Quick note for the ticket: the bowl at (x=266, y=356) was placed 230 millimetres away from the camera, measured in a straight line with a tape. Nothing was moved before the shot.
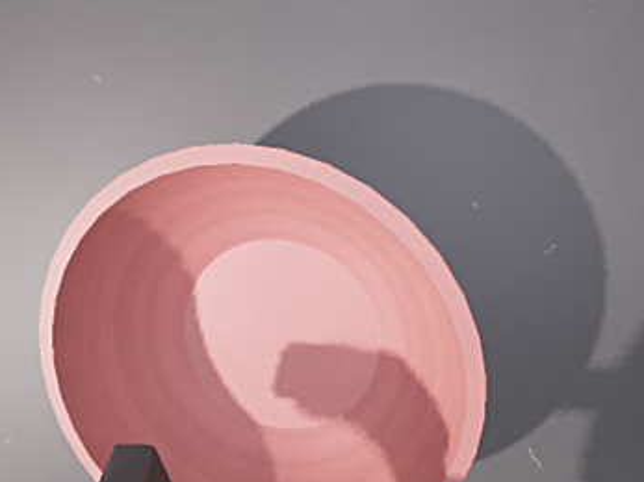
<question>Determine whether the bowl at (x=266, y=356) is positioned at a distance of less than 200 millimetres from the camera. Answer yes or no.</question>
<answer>no</answer>
